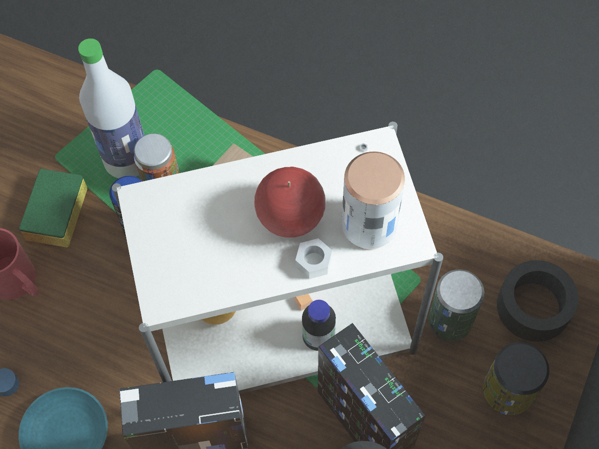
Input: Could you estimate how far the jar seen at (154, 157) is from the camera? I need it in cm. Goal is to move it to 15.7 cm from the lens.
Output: 148.6
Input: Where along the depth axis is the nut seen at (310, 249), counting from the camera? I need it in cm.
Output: 116.8
